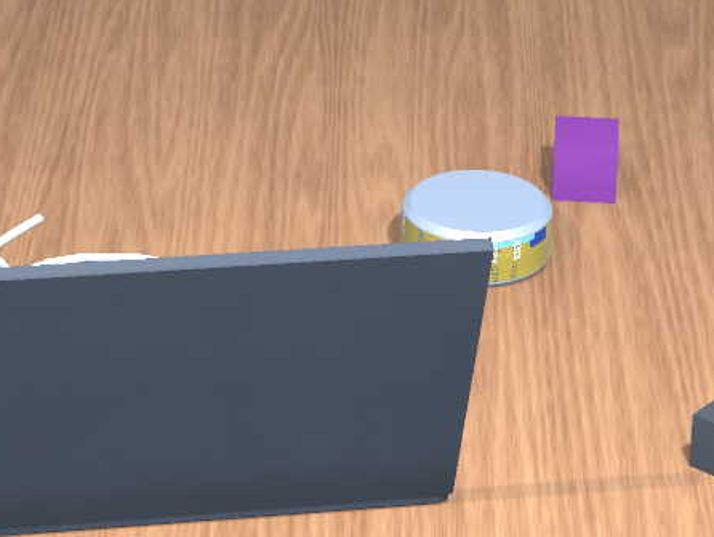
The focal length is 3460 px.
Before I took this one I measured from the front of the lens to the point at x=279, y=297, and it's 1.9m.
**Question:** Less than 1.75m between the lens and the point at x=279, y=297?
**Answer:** no

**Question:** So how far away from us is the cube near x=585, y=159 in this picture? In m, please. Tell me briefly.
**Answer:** The range from the camera to the cube near x=585, y=159 is 2.4m.

